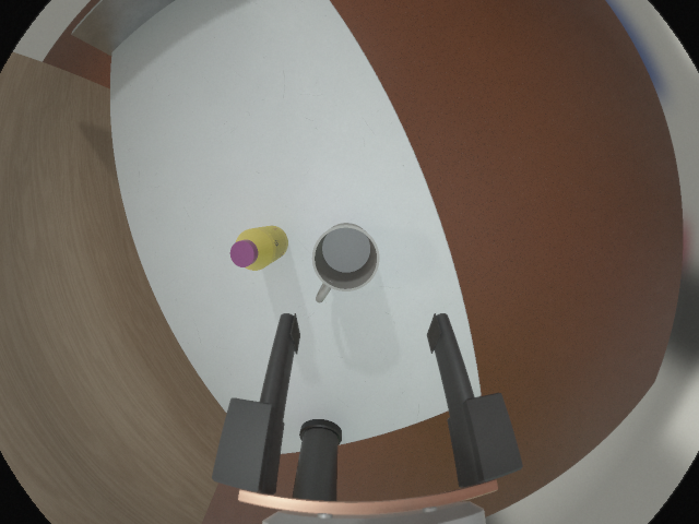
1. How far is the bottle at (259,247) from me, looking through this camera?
Around 27.2 centimetres
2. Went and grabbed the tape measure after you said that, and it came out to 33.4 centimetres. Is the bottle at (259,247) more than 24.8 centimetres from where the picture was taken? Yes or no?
Yes
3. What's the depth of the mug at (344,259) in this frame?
Around 45.3 centimetres
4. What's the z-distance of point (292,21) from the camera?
Around 35.6 centimetres
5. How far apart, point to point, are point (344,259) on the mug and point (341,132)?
Around 23.7 centimetres
